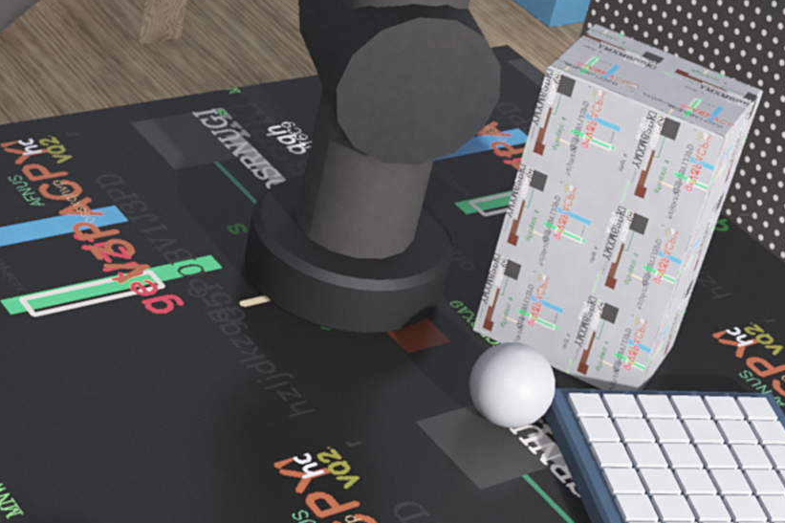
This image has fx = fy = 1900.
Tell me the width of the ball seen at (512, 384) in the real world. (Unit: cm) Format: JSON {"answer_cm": 4.2}
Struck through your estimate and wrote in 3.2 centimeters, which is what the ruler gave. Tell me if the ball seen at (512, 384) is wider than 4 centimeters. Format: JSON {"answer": false}
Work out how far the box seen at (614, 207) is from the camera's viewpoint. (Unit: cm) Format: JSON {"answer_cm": 73.3}
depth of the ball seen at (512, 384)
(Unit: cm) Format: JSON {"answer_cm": 71.7}
